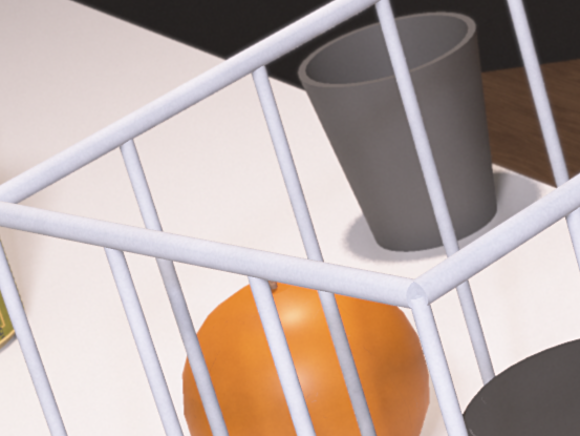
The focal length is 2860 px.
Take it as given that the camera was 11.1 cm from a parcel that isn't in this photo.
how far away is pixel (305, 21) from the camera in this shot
78.4 cm.

